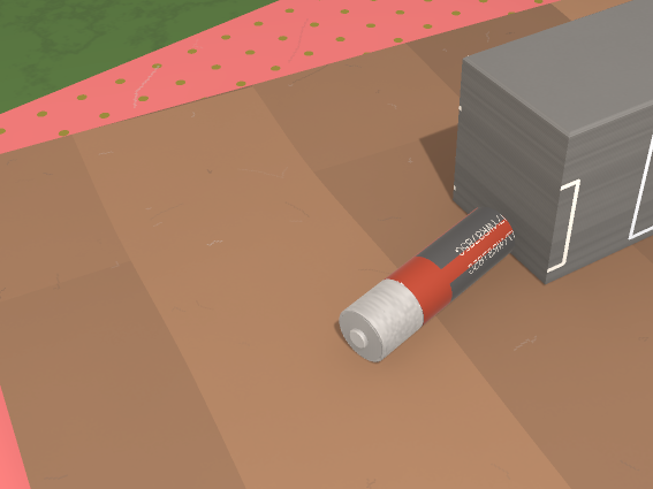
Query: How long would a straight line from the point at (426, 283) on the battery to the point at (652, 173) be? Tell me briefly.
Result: Around 6.4cm, point to point.
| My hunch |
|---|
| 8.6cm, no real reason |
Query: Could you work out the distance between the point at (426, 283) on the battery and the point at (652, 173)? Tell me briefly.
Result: Close to 6.4cm.
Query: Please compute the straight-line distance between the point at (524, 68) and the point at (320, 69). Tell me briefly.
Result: That's roughly 10.5cm.
